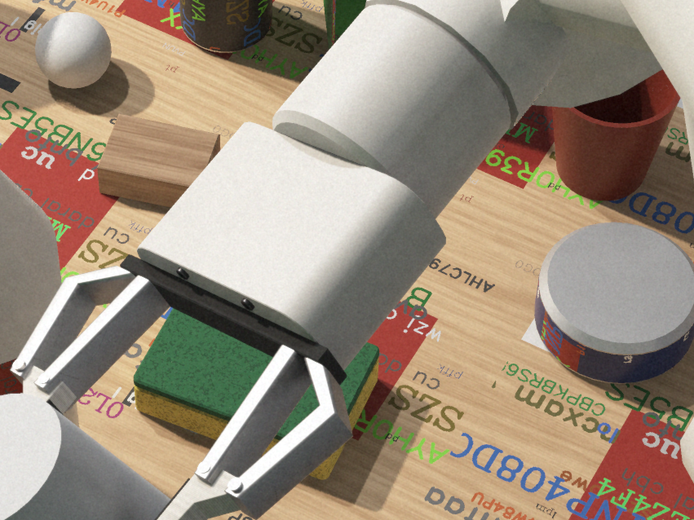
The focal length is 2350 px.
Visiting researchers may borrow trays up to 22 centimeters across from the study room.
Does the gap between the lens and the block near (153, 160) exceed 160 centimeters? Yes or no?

no

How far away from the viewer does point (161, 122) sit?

~128.7 centimeters

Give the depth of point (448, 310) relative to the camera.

~124.4 centimeters

